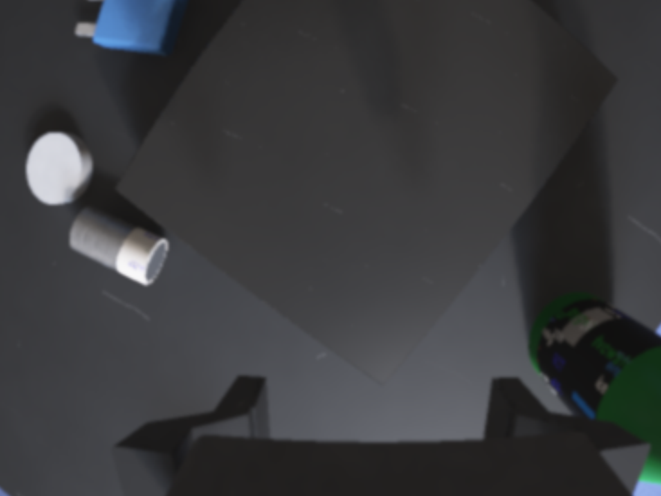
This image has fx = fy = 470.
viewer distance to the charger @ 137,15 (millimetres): 216
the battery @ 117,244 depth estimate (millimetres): 230
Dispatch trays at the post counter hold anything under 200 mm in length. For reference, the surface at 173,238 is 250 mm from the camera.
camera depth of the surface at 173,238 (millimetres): 250
